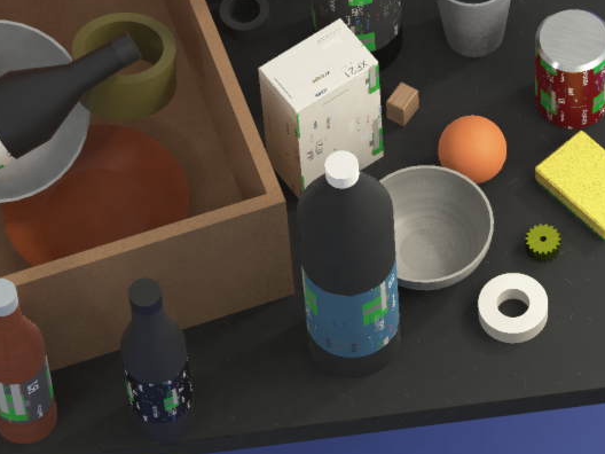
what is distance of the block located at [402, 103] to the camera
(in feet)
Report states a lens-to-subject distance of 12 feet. 12 feet
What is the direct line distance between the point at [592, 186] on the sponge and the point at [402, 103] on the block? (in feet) 0.6 feet
